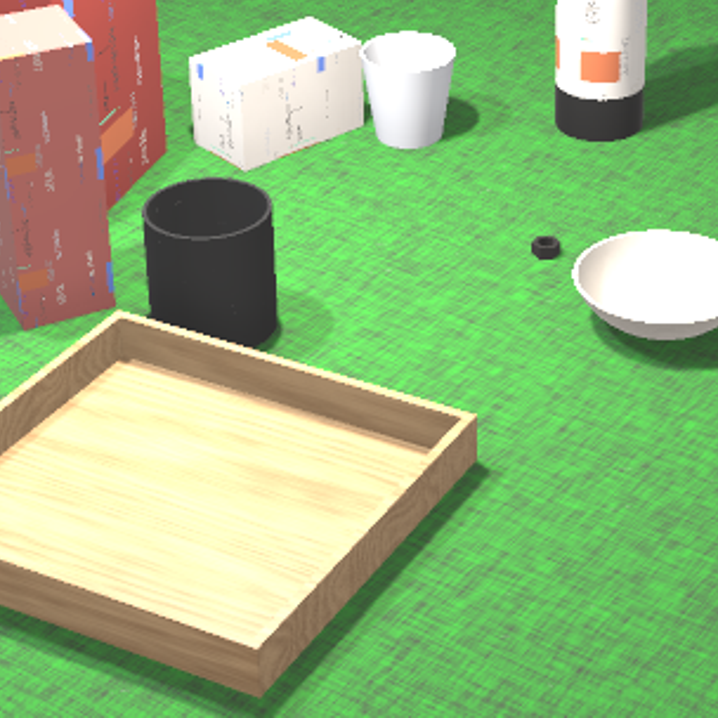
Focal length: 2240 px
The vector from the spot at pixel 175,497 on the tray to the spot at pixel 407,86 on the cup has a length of 50 centimetres.
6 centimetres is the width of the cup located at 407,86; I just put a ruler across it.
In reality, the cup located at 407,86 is 6 centimetres wide.
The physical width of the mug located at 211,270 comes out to 8 centimetres.
